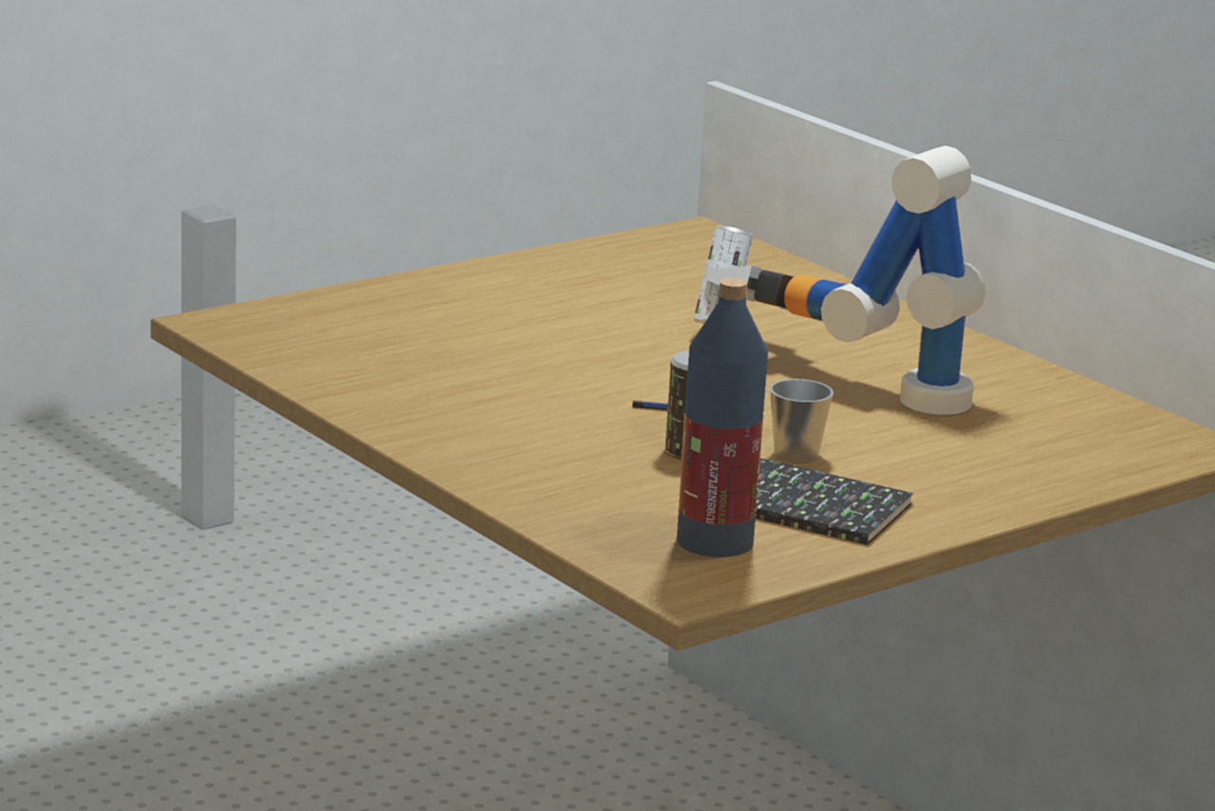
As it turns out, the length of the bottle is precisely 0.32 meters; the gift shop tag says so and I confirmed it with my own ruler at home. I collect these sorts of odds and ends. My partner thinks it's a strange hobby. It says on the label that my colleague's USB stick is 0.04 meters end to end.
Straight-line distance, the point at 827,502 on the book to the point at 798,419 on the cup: 0.15 meters.
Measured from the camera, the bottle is 3.25 meters away.
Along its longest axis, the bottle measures 0.32 meters.
